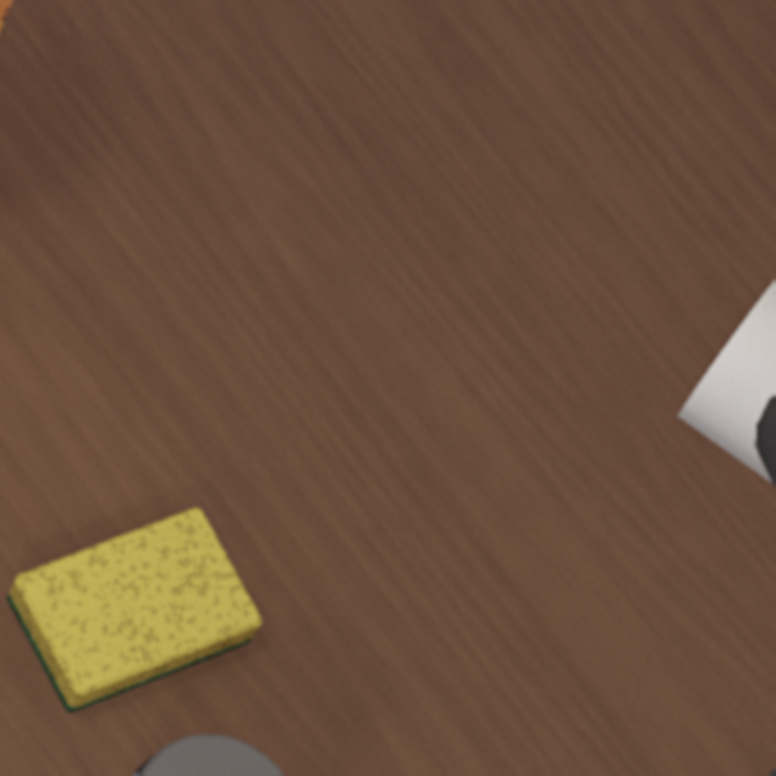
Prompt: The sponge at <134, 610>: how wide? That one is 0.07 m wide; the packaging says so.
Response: 0.07 m

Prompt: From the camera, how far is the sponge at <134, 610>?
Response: 2.69 m

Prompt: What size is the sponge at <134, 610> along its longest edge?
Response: 0.11 m

